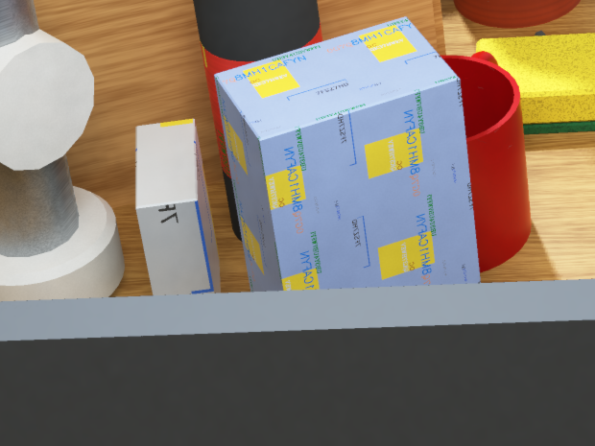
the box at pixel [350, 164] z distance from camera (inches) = 42
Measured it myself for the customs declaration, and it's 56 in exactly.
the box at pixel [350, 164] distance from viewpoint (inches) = 56
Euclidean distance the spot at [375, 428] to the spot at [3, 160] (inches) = 24
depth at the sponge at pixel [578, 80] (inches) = 69
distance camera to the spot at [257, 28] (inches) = 62
